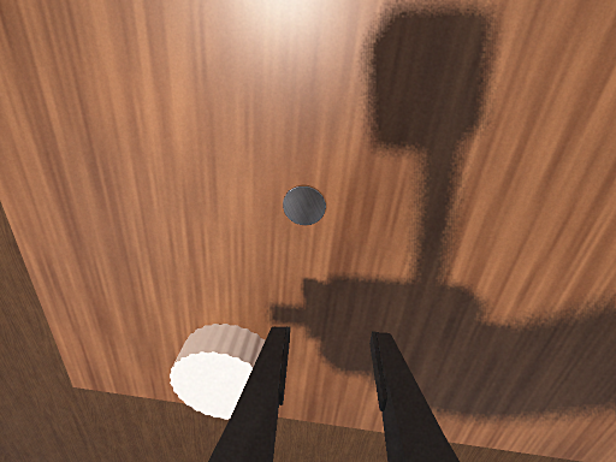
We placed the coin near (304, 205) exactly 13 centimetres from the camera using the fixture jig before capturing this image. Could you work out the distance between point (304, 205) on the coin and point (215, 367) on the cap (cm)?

Approx. 8.6 centimetres.

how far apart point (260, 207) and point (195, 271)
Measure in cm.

Approx. 4.5 centimetres.

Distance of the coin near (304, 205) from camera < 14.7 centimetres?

Yes.

